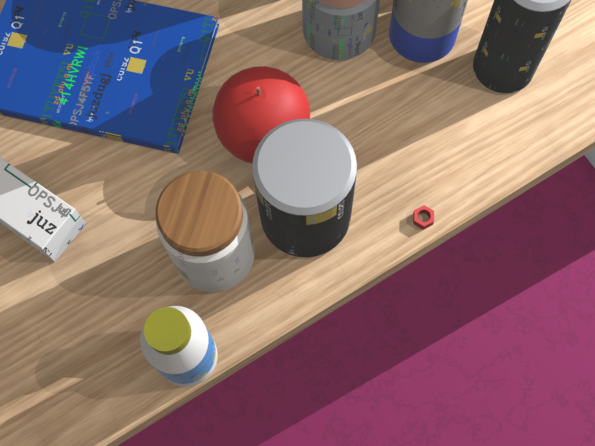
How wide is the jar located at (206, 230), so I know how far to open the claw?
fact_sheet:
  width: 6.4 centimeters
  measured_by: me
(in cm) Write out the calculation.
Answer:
True size ≈ 6.4 cm (as stated)
So the width is 6.4 cm.
